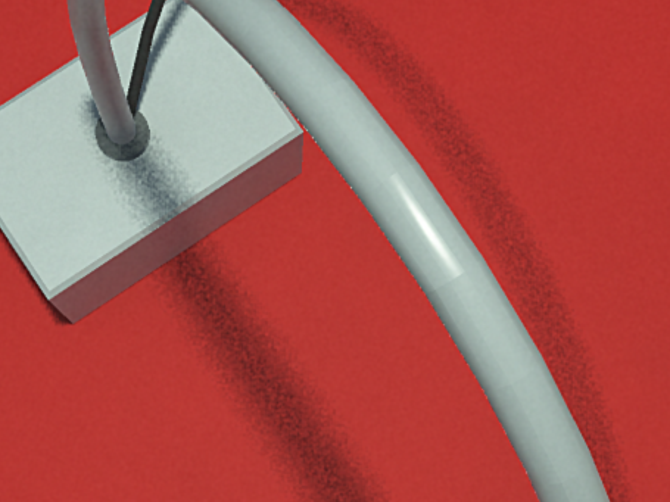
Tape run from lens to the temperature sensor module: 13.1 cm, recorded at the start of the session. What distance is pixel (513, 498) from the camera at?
~58.5 cm
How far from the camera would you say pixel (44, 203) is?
~53.1 cm
